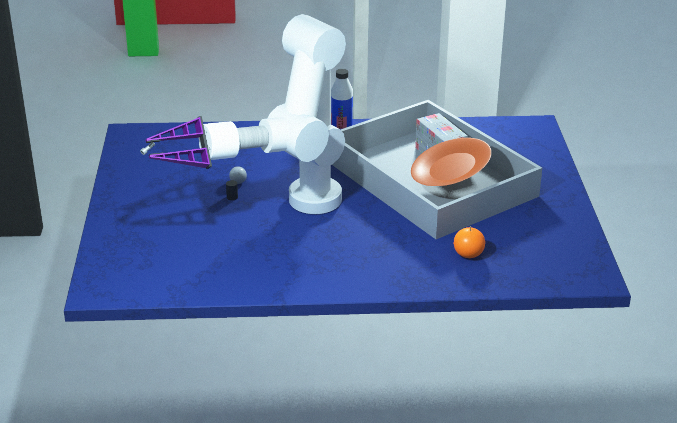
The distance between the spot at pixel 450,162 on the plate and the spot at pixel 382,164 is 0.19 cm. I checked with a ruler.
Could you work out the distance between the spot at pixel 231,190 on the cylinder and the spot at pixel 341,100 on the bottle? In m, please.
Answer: Around 0.4 meters
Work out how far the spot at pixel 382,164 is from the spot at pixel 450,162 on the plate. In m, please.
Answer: That 0.19 cm doesn't fit this picture. I'd estimate 0.19 meters.
